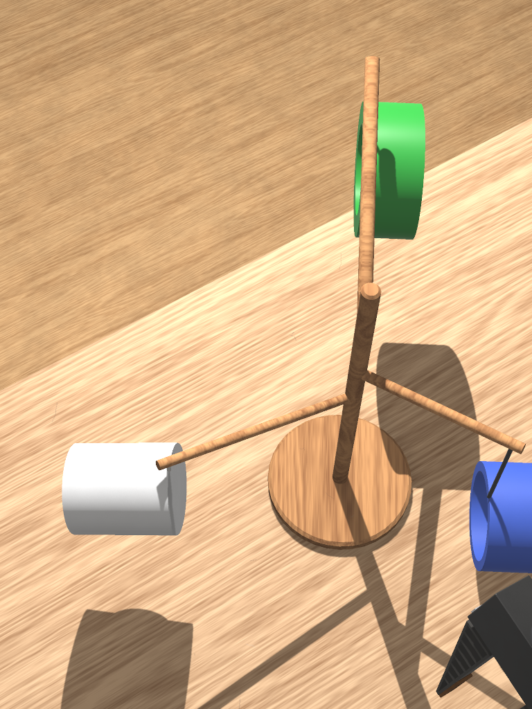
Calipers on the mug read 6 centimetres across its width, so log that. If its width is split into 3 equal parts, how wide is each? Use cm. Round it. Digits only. 2
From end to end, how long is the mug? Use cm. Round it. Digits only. 9
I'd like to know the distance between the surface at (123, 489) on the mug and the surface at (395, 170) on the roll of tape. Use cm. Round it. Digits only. 28
